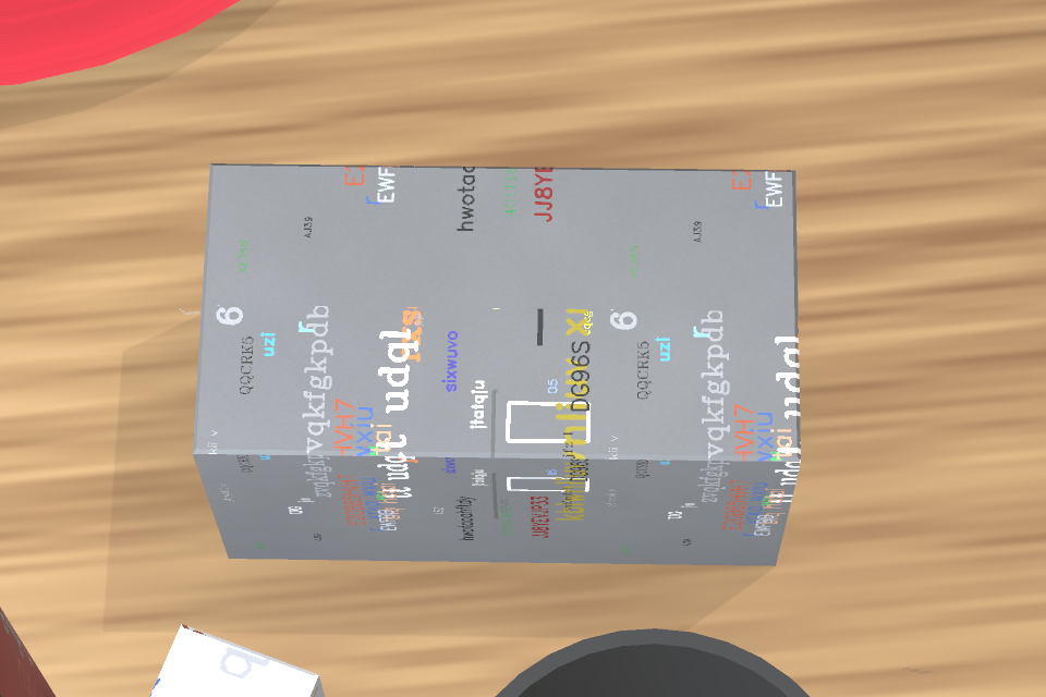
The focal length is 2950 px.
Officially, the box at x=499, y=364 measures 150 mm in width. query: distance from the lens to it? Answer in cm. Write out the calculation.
Real span ≈ 15.0 cm (as stated)
Edge pixels: (198, 360), (799, 368)
Apparent span = √((799 − 198)² + (368 − 360)²) = 601 px
Depth = focal length × real span ÷ apparent span = 2950 × 15.0 ÷ 601 = 73.6 cm
